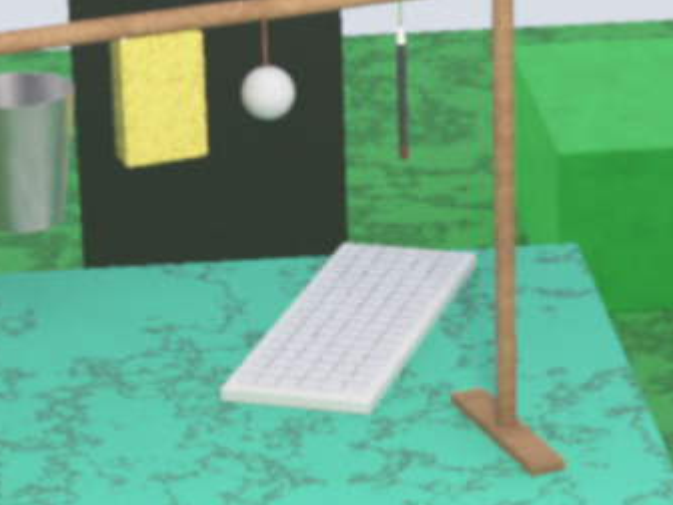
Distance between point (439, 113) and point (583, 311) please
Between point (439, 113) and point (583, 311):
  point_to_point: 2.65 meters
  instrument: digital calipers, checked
2.65 meters
